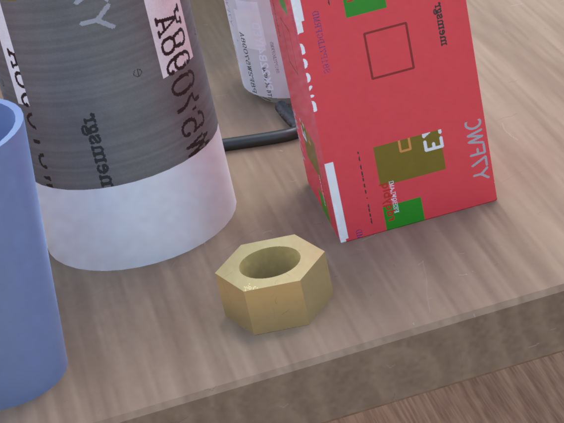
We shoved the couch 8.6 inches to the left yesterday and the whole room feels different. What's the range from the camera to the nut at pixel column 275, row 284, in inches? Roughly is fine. Maybe 26 inches.
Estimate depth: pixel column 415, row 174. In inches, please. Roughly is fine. Close to 29 inches.
